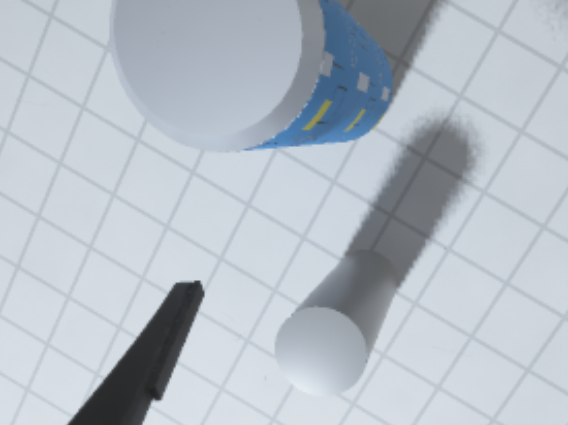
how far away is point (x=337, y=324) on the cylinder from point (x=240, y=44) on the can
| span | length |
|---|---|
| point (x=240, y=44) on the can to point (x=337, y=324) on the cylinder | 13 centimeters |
Straight line: 13 centimeters.

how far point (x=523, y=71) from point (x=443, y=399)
22.6 centimeters

